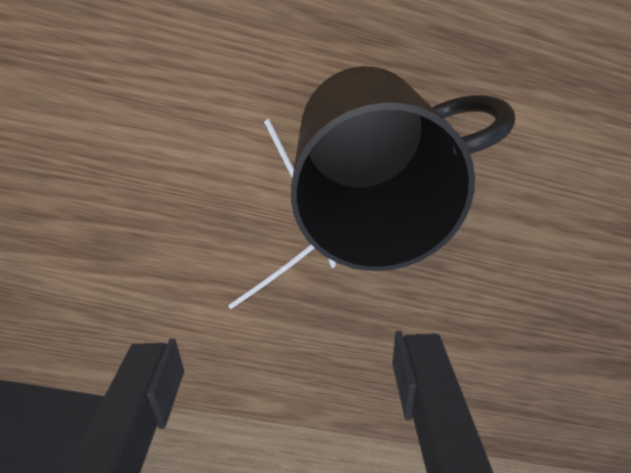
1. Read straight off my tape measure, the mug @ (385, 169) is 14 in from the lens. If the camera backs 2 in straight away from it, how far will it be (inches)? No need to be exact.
That would be 16 in.
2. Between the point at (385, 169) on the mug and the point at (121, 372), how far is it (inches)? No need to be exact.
I get 11 in.
